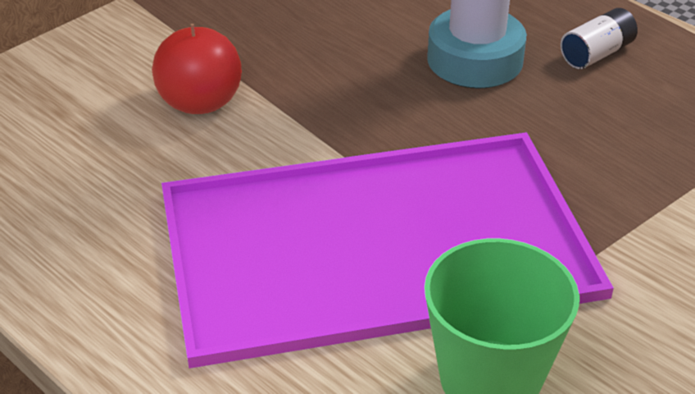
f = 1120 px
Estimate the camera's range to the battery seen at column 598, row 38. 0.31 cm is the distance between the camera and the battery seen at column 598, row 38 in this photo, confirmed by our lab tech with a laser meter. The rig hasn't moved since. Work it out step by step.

0.31 cm can't be right, so I'll go by the picture.
Real size ≈ 3.2 cm
Opposite edges: (590, 21), (608, 54)
Apparent size = sqrt((608 - 590)^2 + (54 - 21)^2) = 38 px
Distance = focal length * real size / apparent size = 1120 * 3.2 / 38 = 94.3 cm
